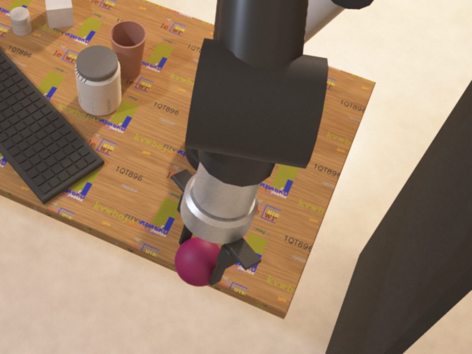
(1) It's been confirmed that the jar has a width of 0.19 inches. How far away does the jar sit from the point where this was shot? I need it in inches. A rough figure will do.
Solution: 47 inches
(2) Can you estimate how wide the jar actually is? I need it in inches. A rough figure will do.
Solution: I think there's been a mix-up: it looks like 3 inches, not 0.19 inches.
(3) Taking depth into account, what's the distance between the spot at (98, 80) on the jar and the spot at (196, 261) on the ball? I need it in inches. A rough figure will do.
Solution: 20 inches
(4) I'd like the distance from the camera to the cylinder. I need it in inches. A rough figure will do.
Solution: 53 inches
